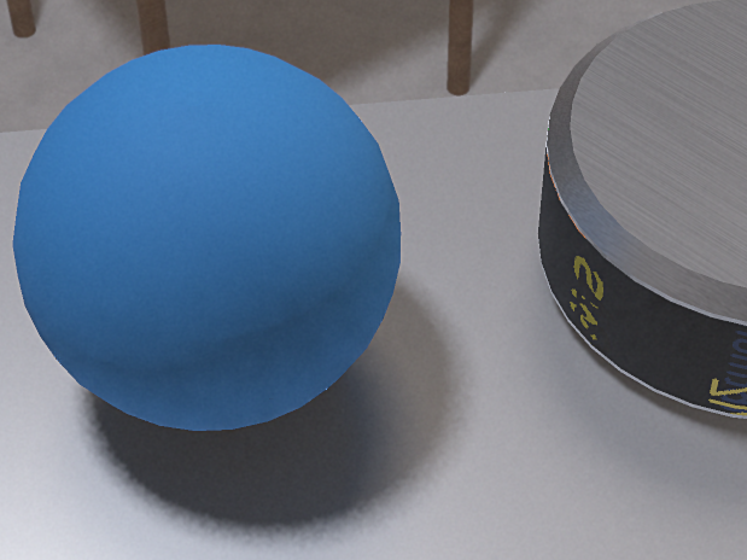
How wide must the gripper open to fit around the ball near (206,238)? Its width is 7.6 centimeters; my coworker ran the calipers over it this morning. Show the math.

True size = 7.6 cm, as given
There's nothing to calculate: the width is 7.6 cm.
